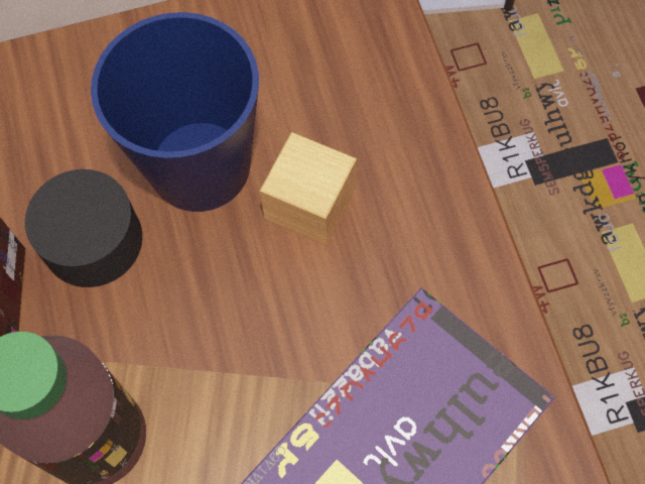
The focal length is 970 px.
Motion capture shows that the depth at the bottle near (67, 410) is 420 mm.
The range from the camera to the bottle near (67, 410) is 420 mm.
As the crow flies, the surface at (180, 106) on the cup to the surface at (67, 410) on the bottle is 224 mm.
